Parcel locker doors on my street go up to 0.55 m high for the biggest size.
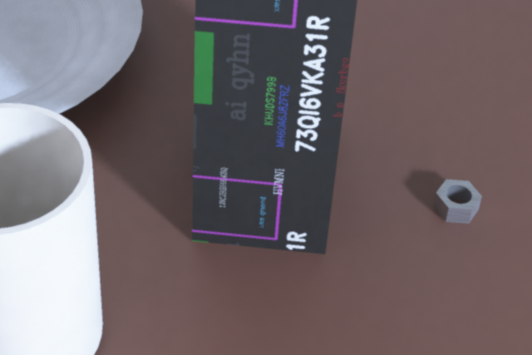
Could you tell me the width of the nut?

about 0.021 m

